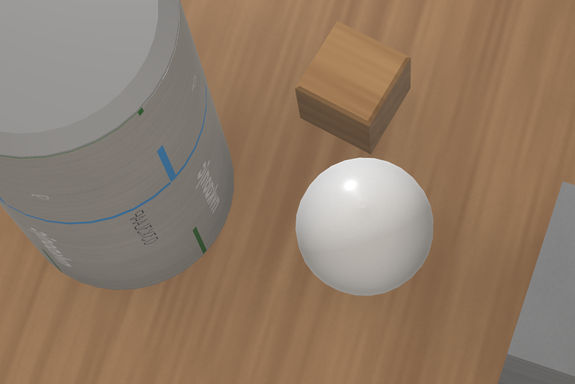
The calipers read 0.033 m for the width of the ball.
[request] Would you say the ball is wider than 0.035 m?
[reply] no
